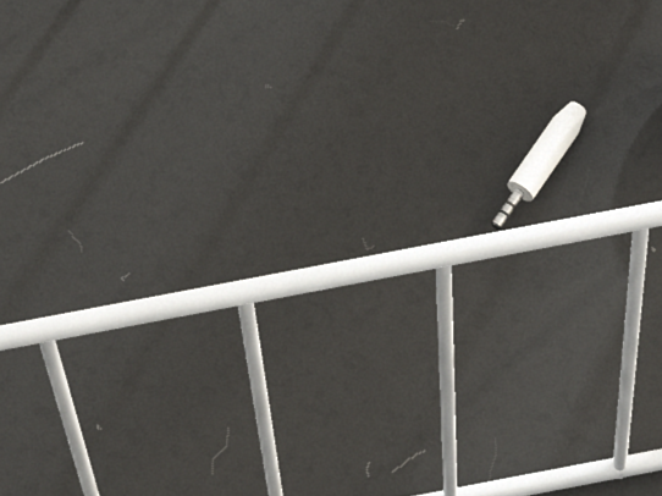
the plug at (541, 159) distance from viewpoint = 37.4 in
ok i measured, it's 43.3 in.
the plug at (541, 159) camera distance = 43.3 in
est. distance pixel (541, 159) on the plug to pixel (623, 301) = 2.2 in
